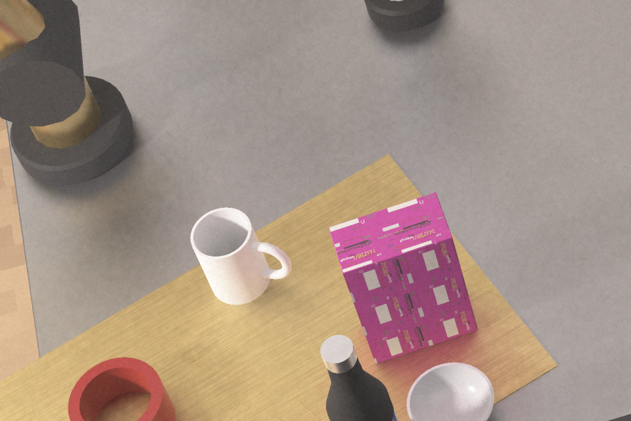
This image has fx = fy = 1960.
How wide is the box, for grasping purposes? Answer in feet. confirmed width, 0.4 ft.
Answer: 0.4 ft
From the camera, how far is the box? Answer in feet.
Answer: 7 ft
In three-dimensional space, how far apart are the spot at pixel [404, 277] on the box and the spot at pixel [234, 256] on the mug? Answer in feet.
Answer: 0.8 ft
